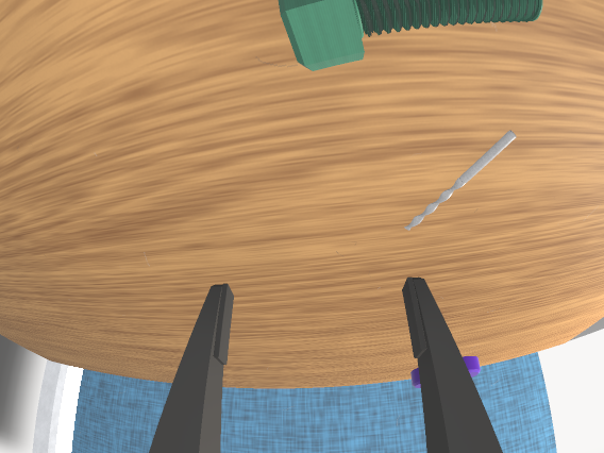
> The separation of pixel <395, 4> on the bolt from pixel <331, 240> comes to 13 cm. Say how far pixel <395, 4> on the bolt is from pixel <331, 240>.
13 cm.
